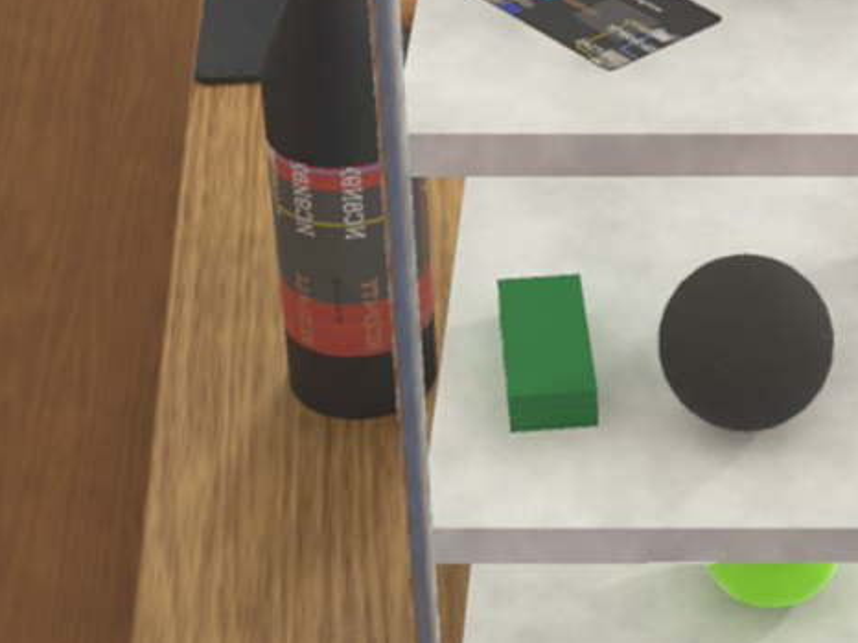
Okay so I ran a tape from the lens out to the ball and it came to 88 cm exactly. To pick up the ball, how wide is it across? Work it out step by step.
Distance = 88.0 cm (your figure)
Endpoints: (658, 342), (833, 342)
Apparent size = 833 - 658 = 175 px
Focal length ≈ 2430 px
Actual size = distance × apparent size / focal length = 88.0 × 175 / 2430 = 6.3 cm
